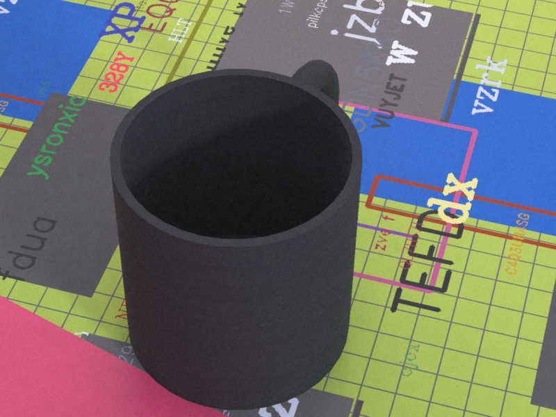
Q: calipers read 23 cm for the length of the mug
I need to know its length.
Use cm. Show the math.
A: Physical size = 23.0 cm, as given
Answer: 23.0 cm
